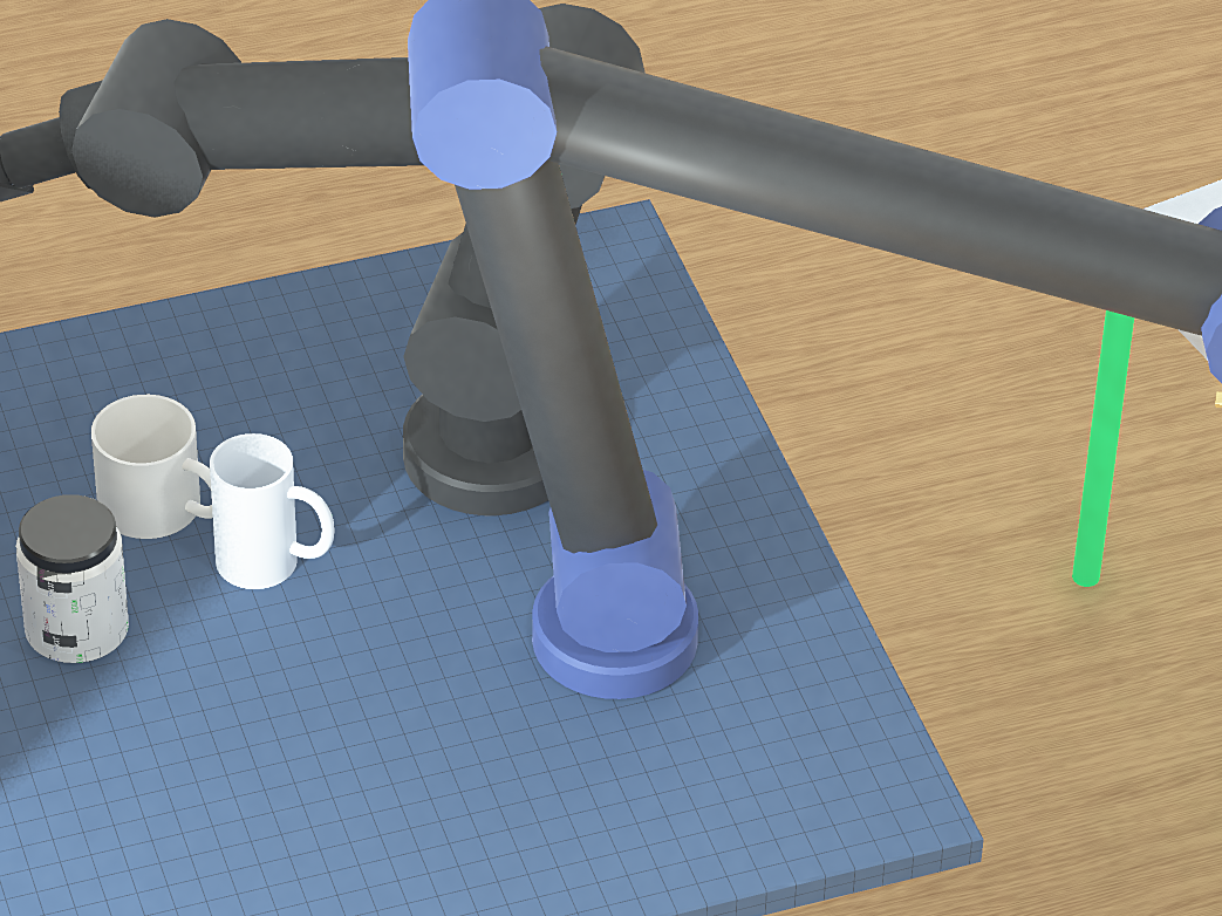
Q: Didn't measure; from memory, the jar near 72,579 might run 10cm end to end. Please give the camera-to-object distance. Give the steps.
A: Real span ~ 13.1 cm
Endpoints: (64, 496), (80, 660)
Span in the image = sqrt((80 - 64)**2 + (660 - 496)**2) = 165 px
Focal length ~ 4490 px
Depth = focal length * real span / span in the image = 4490 * 13.1 / 165 = 356.5 cm
